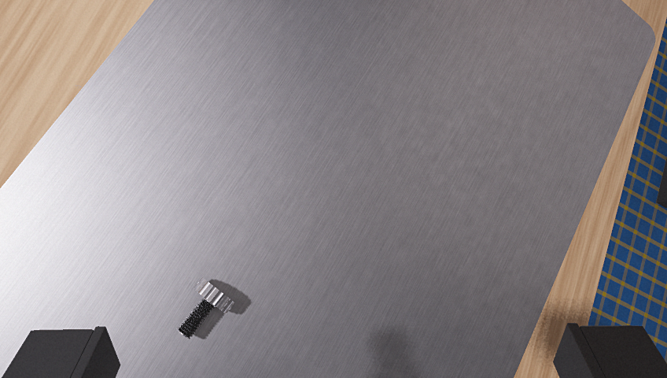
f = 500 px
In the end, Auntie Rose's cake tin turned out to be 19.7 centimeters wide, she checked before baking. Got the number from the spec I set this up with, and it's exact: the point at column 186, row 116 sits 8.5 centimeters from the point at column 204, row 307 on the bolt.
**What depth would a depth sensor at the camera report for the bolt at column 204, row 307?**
20.9 centimeters

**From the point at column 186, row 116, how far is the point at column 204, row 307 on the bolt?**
8.5 centimeters

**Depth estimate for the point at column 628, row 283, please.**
95.8 centimeters

